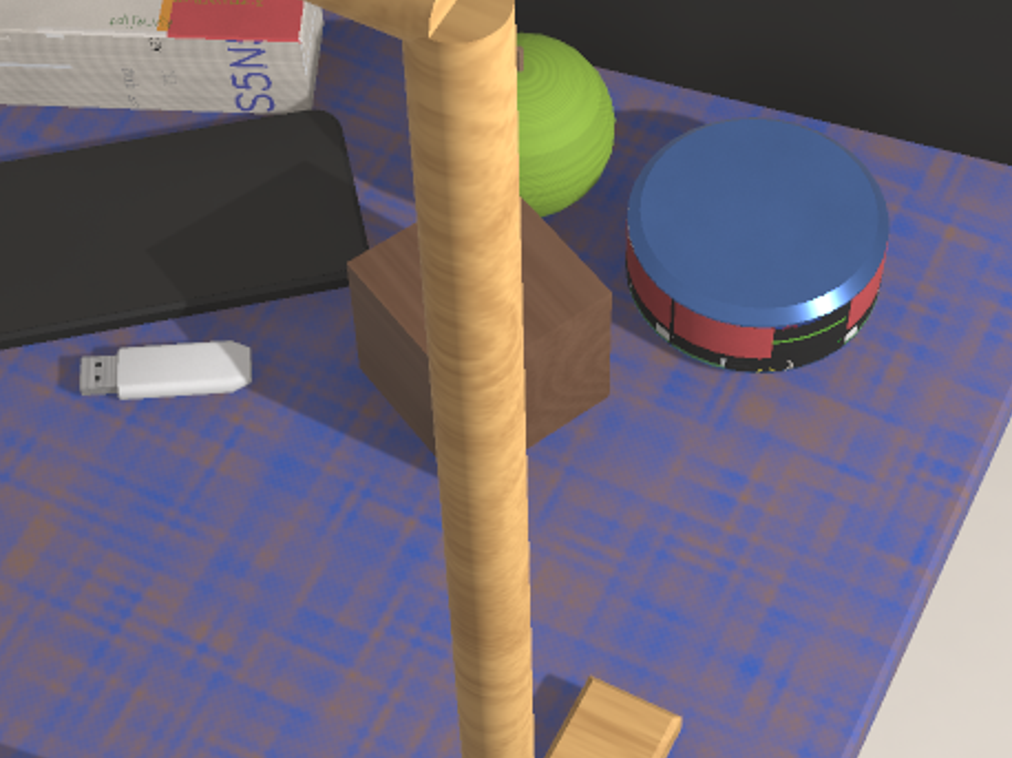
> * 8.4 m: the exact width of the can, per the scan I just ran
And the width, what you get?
That 8.4 m doesn't fit this picture. I'd estimate 8.4 cm.
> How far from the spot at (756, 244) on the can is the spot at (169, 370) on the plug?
19.2 cm.
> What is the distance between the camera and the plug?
76.7 cm.
